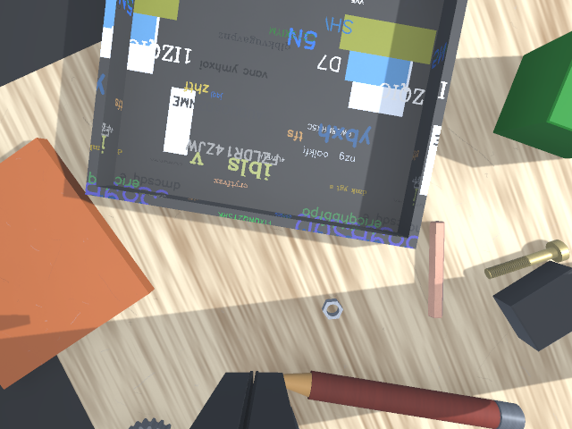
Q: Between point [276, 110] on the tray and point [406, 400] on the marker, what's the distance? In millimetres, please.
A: 166
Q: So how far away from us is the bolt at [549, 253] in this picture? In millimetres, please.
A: 192
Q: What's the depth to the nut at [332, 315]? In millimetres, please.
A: 201
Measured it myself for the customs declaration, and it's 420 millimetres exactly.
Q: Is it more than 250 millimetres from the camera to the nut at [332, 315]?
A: yep
